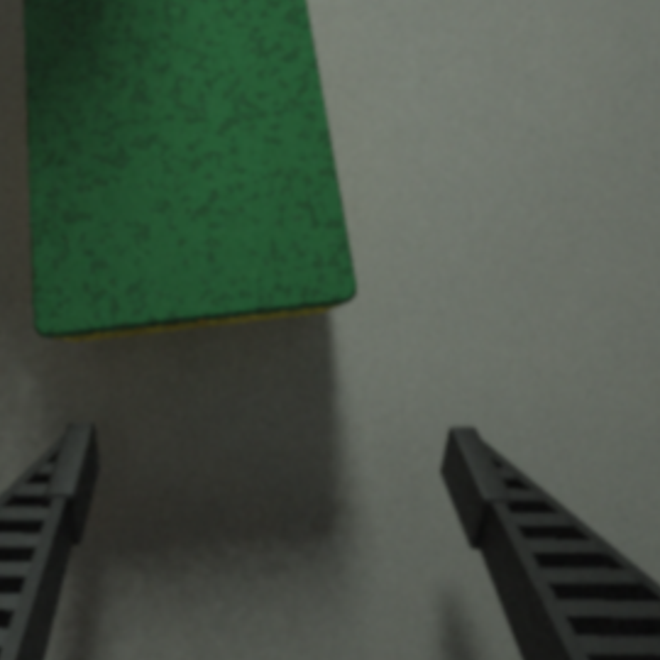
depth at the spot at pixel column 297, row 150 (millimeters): 124
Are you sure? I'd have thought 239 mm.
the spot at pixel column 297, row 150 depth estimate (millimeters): 124
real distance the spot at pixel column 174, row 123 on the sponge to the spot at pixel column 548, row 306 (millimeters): 106
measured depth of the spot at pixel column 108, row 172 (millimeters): 115
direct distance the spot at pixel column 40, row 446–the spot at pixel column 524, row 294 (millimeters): 126
